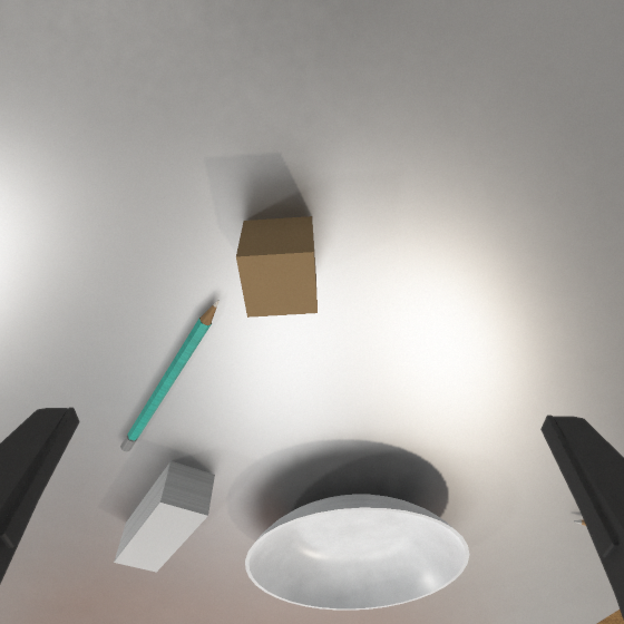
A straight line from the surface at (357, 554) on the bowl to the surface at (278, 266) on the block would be 331mm long.
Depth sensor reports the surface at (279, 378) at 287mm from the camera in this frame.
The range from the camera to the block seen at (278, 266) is 199mm.
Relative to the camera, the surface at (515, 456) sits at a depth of 341mm.
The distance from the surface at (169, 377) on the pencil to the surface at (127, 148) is 131mm.
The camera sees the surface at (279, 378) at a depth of 287mm.
